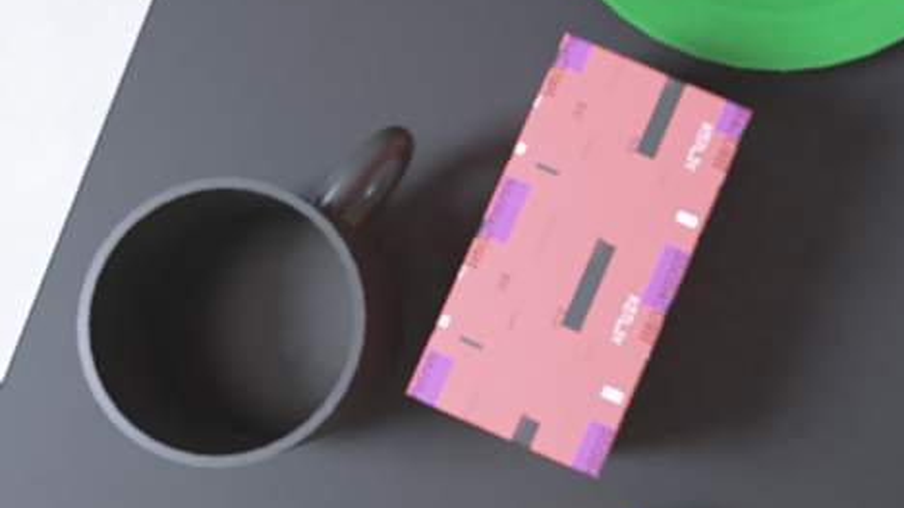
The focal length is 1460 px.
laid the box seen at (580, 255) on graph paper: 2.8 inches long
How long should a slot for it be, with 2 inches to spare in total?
4.8 inches

